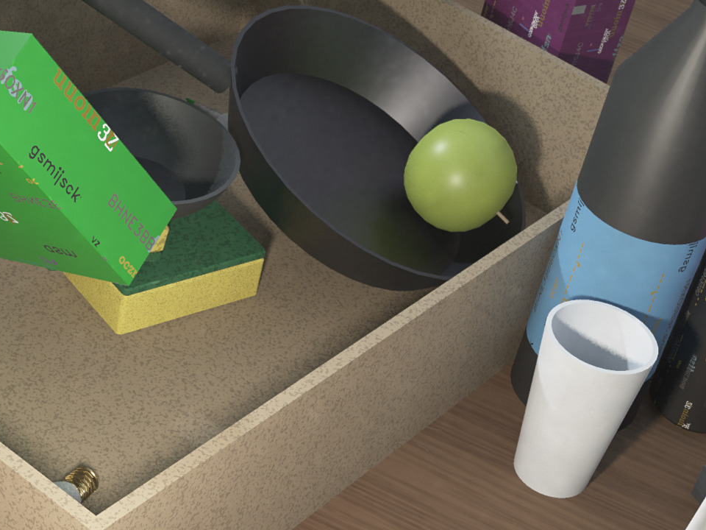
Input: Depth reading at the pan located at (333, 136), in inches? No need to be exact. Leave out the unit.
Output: 48
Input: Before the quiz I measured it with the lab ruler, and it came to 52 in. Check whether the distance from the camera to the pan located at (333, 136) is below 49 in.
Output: no
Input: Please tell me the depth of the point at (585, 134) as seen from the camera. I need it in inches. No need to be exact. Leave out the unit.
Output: 54
